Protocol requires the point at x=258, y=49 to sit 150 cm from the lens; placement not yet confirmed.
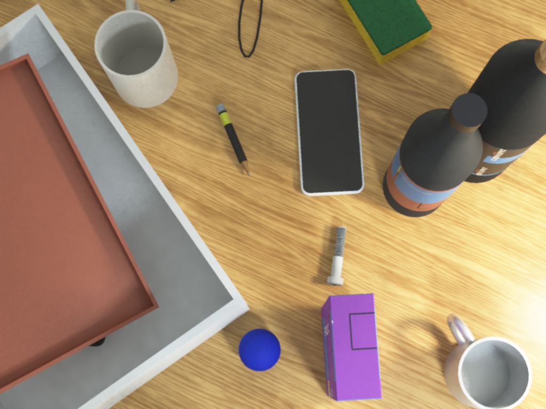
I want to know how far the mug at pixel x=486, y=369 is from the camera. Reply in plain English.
Approximately 95.4 cm.
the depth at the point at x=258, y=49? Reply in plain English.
103.6 cm from the camera.
